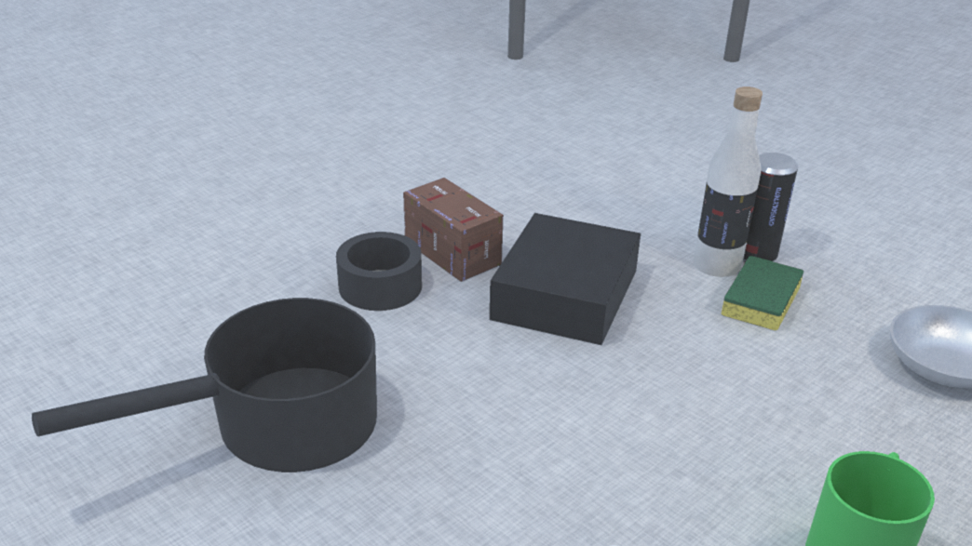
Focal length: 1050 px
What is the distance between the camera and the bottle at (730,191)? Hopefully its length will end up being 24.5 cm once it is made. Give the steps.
Real size ≈ 23.6 cm
Opposite edges: (713, 276), (751, 87)
Apparent size = √((751 - 713)² + (276 - 87)²) = 193 px
Depth = focal length × real size / apparent size = 1050 × 23.6 / 193 = 128.4 cm
